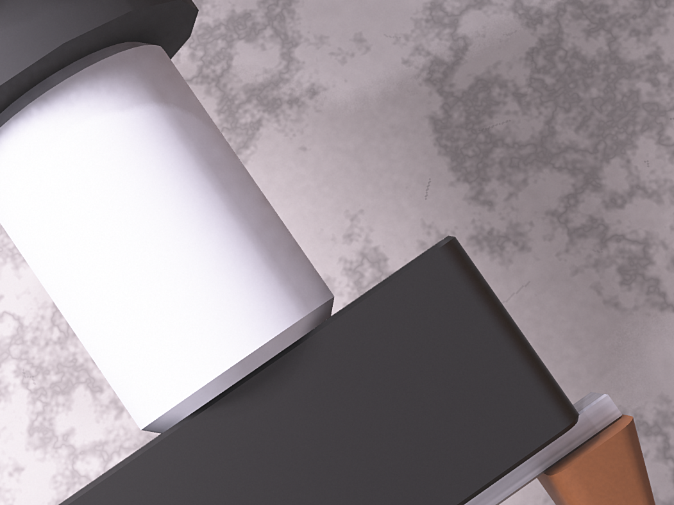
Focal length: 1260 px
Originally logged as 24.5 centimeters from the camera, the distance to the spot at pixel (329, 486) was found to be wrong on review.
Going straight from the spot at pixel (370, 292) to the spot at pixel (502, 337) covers 2.7 centimeters.
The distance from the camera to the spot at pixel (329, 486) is 24.6 centimeters.
